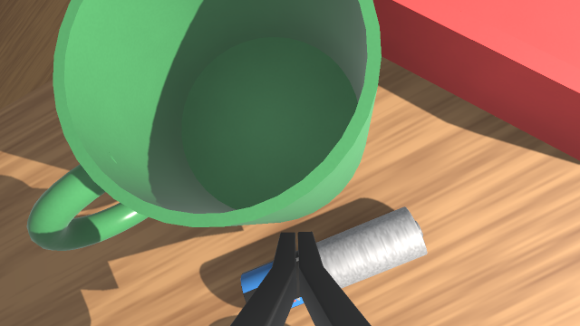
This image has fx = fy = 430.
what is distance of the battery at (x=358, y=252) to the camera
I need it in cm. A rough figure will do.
~15 cm
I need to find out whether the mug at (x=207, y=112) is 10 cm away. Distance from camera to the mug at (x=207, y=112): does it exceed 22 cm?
no
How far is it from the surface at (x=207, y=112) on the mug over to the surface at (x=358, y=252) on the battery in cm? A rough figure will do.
~8 cm
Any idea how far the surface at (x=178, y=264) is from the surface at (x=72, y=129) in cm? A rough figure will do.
~9 cm
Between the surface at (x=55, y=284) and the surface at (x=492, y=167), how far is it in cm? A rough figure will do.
~18 cm
